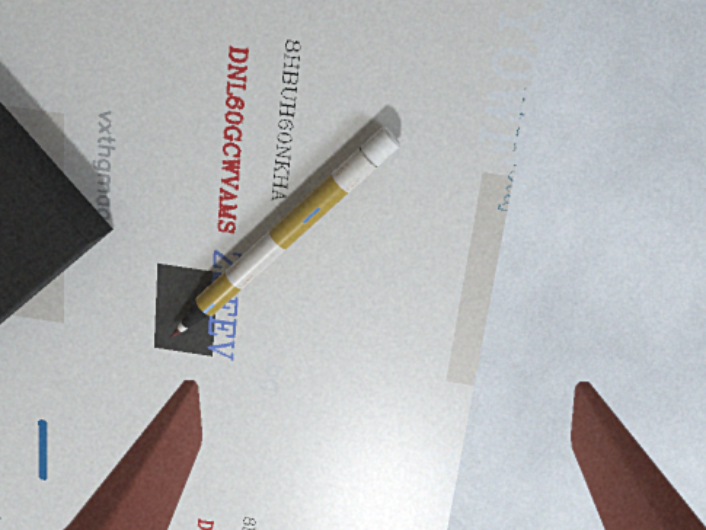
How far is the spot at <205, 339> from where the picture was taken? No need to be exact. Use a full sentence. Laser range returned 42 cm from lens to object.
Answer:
The camera sees the spot at <205, 339> at a depth of 42 cm.
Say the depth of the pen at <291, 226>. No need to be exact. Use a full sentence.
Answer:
In camera coordinates, the pen at <291, 226> has a depth of 38 cm.
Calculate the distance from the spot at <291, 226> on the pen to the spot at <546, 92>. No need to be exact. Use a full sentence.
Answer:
The Euclidean distance from the spot at <291, 226> on the pen to the spot at <546, 92> measures 15 cm.
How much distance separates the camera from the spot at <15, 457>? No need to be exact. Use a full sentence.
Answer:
In camera coordinates, the spot at <15, 457> has a depth of 46 cm.
